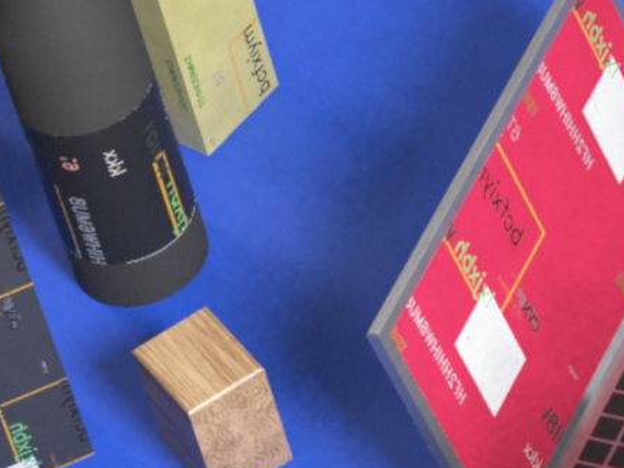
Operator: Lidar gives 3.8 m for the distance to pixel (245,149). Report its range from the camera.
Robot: 3.8 m
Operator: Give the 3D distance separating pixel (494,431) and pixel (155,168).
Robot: approx. 0.34 m
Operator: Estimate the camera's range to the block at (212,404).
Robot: approx. 3.51 m
